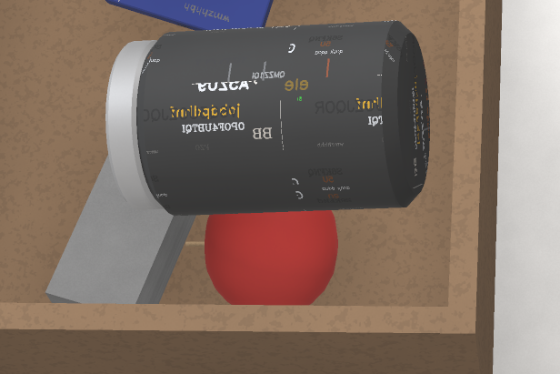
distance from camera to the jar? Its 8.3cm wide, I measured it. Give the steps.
True size ≈ 8.3 cm (given)
Edges: (263, 27), (272, 211)
Size in the image = √((272 − 263)² + (211 − 27)²) = 184 px
Focal length ≈ 1950 px
Distance from the camera = focal length × true size ÷ size in the image = 1950 × 8.3 ÷ 184 = 88.0 cm
